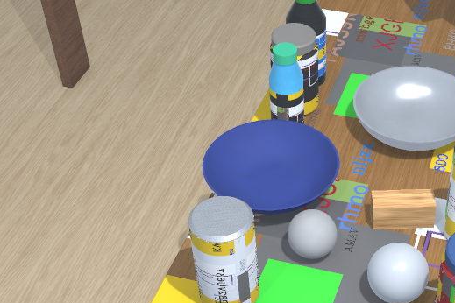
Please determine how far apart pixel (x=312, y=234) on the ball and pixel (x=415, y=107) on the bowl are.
31.9 cm.
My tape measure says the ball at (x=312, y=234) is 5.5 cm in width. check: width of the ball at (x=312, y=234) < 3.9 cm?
No.
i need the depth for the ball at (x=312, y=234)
96.7 cm.
